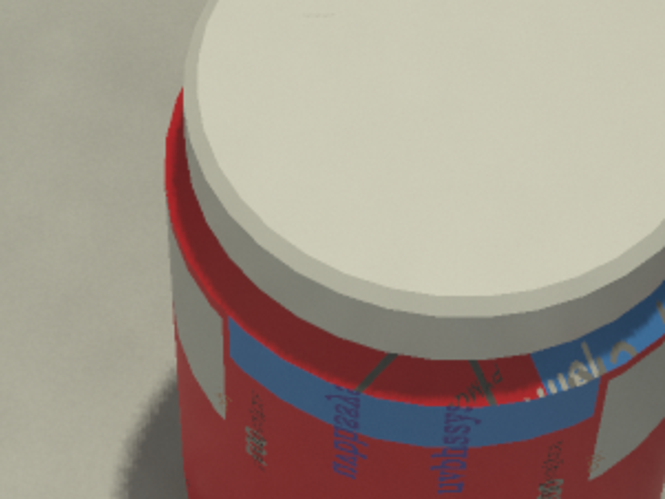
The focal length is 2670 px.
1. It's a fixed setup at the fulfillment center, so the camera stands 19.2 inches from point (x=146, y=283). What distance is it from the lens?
19.2 inches.
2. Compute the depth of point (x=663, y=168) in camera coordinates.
14.4 inches.
